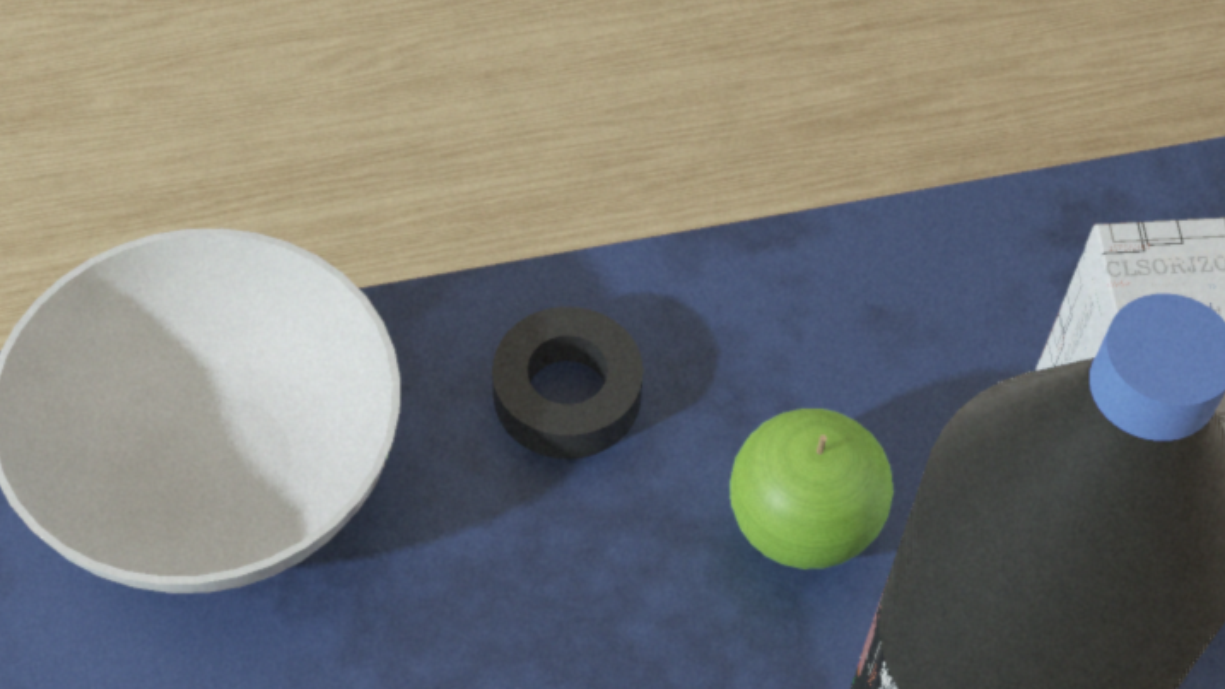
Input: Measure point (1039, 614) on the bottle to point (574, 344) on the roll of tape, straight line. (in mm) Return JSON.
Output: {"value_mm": 340}
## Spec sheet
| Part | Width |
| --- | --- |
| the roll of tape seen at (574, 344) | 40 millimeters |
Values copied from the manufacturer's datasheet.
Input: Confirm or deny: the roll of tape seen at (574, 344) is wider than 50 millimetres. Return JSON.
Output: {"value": false}
